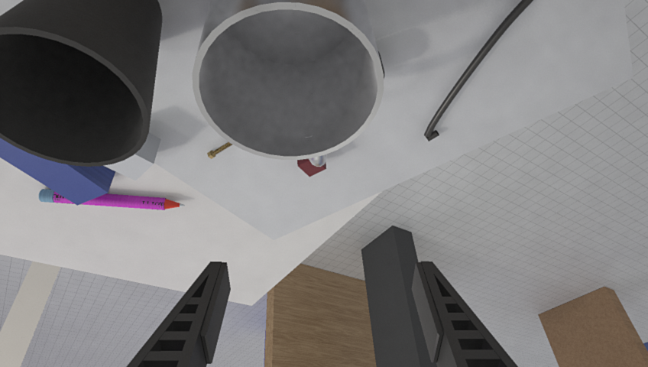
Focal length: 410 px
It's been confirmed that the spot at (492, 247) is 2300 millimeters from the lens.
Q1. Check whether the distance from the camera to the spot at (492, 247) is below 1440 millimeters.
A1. no

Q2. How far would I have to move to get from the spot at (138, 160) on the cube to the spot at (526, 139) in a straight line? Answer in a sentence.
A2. I get 1659 millimeters.

